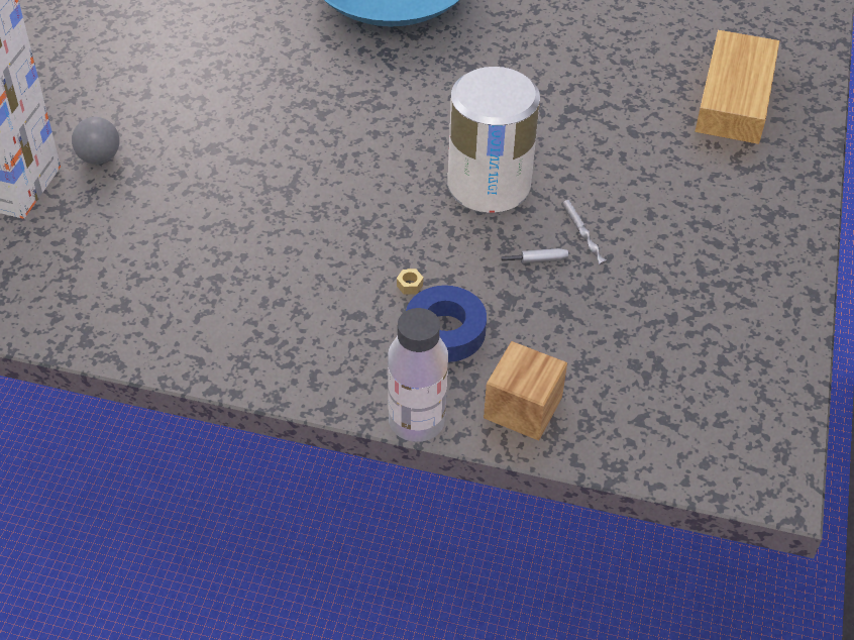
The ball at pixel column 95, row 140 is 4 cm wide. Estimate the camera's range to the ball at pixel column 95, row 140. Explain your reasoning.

Actual span: about 4.0 cm (given)
Edge pixels: (78, 123), (112, 157)
Span in pixels = sqrt((112 - 78)^2 + (157 - 123)^2) = 48 px
Focal length: about 1330 px
Distance from the camera = focal length * actual span / span in pixels = 1330 * 4.0 / 48 = 110.8 cm
